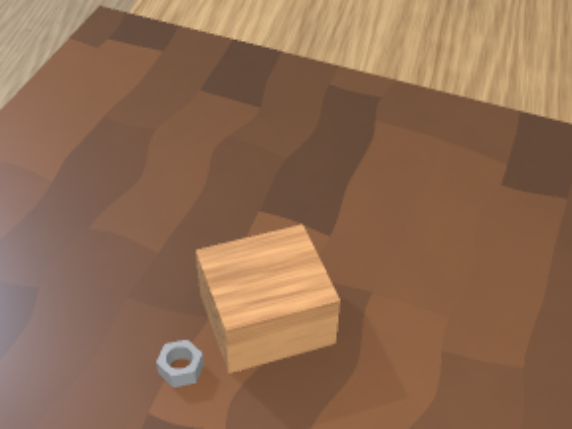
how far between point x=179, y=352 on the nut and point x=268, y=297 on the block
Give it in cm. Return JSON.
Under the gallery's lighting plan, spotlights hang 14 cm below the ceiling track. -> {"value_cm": 5.4}
